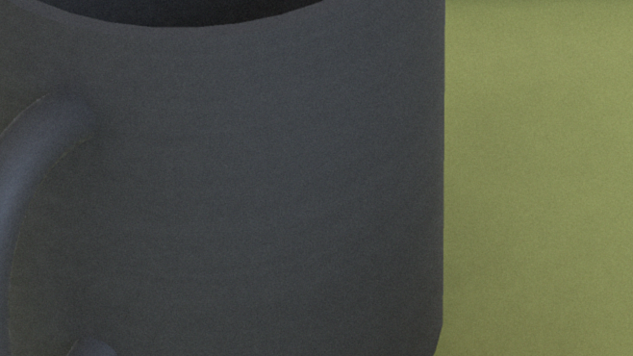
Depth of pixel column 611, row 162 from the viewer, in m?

0.538 m.

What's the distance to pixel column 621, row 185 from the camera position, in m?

0.533 m.

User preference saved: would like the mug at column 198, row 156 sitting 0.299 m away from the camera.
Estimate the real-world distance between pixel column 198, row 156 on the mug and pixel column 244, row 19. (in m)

0.091 m.

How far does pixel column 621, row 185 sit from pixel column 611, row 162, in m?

0.008 m.

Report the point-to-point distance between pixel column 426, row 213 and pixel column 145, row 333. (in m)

0.056 m.

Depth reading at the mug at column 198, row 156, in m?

0.425 m.

